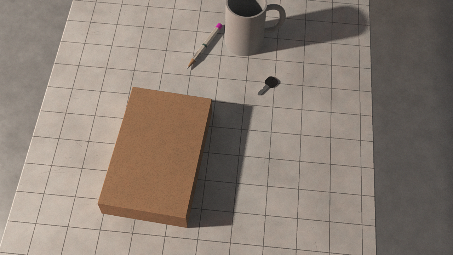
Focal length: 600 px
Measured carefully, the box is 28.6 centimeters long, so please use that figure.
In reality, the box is 18.3 centimeters wide.
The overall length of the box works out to 28.6 centimeters.
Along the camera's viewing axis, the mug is 135.4 centimeters out.
